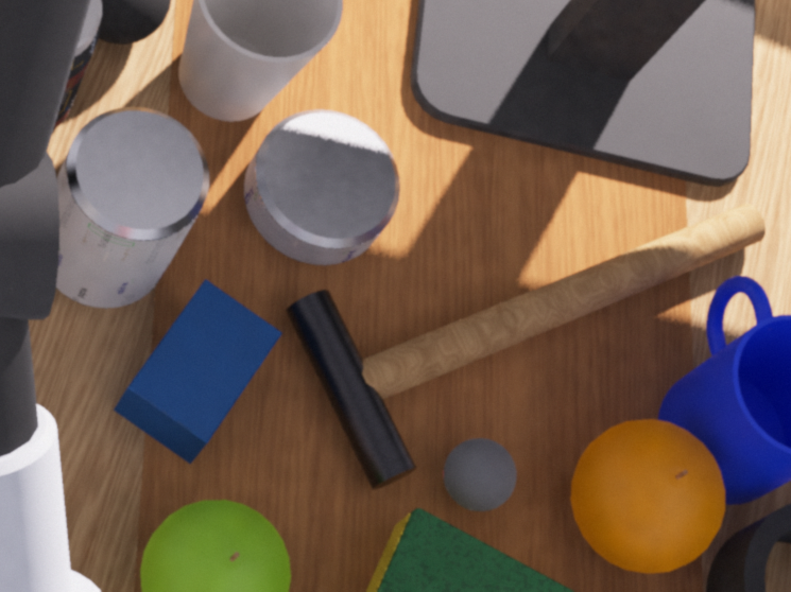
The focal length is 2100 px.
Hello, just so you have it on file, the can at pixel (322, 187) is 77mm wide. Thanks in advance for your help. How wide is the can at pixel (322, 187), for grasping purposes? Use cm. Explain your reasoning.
True span ≈ 7.7 cm, as given
No estimate is needed, so the answer is 7.7 cm.
